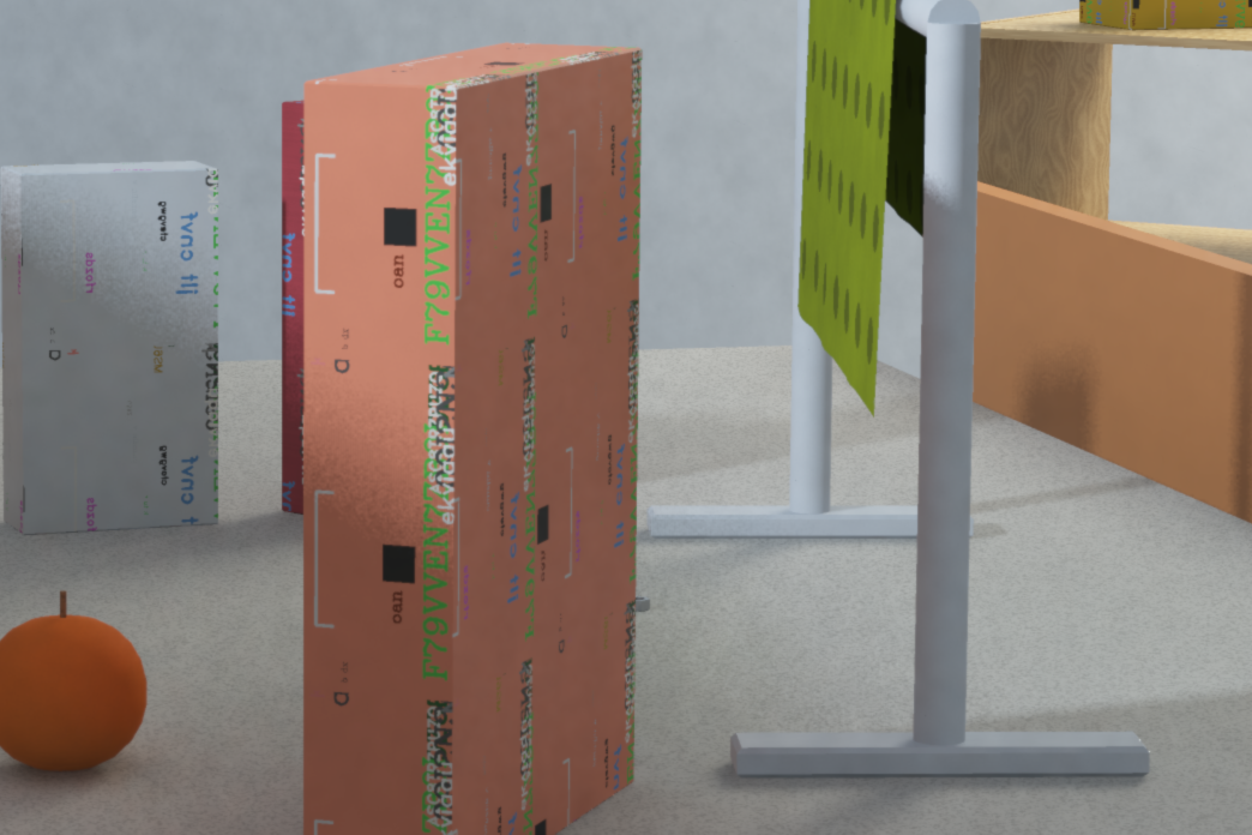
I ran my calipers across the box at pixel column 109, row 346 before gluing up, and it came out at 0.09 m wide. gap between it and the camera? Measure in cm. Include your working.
Actual span = 9.0 cm (from the question)
Edges: (2, 347), (217, 347)
Apparent span = 217 - 2 = 215 px
Focal length ~ 4630 px
Distance = focal length * actual span / apparent span = 4630 * 9.0 / 215 = 193.8 cm
